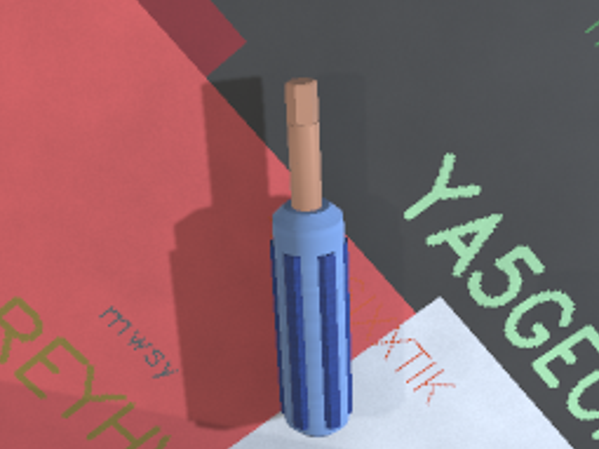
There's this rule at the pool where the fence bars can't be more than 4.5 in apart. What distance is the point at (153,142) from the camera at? Somewhere near 8.8 in.
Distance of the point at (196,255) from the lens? Maybe 9.4 in.
